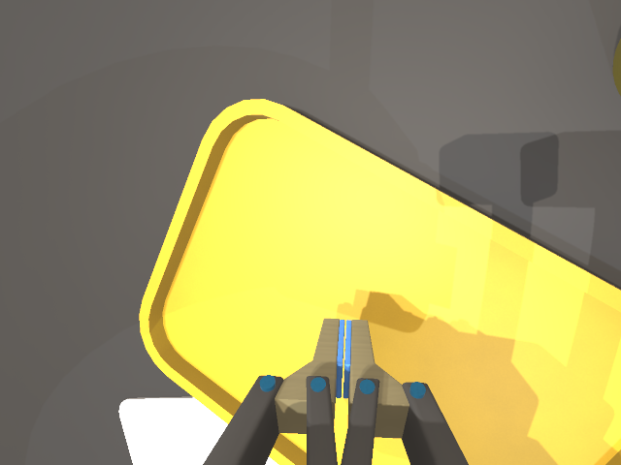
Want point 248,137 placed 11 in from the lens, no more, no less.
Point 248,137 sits 7 in from the camera.
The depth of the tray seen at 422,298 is 6 in.
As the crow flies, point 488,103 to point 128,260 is 9 in.
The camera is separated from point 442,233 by 5 in.
